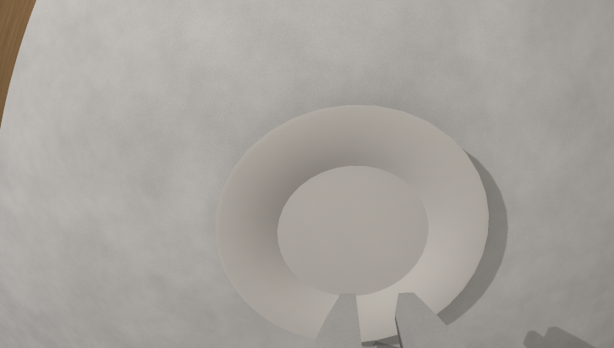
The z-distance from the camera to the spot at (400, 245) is 214 mm.
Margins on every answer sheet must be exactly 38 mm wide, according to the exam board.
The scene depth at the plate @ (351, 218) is 209 mm.
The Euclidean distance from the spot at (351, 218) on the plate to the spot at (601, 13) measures 213 mm.
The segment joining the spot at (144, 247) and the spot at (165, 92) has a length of 112 mm.
